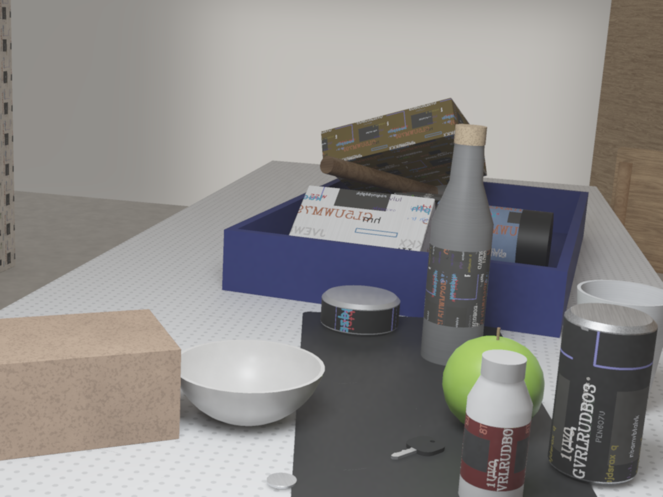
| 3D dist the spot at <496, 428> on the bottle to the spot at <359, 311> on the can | 36.7 centimetres. |
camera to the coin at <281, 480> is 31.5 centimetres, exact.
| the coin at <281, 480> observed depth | 31.5 centimetres. |
